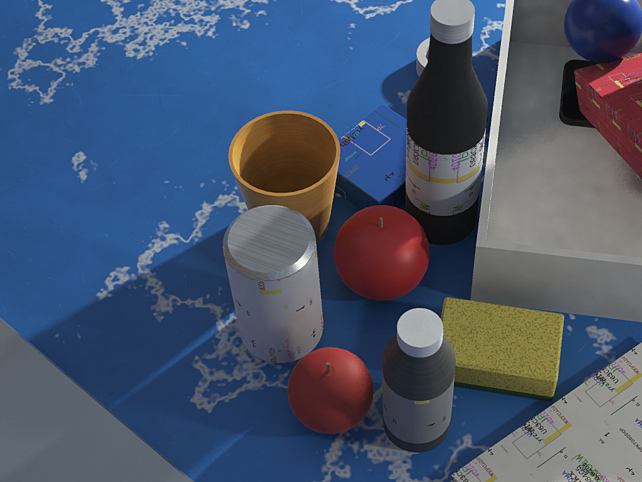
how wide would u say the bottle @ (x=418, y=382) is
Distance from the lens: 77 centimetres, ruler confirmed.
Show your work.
Depth = 77.0 cm (from the question)
Edge pixels: (382, 380), (454, 380)
Apparent span = 454 − 382 = 72 px
Focal length ≈ 1140 px
Physical span = depth × apparent span ÷ focal length = 77.0 × 72 ÷ 1140 = 4.9 cm
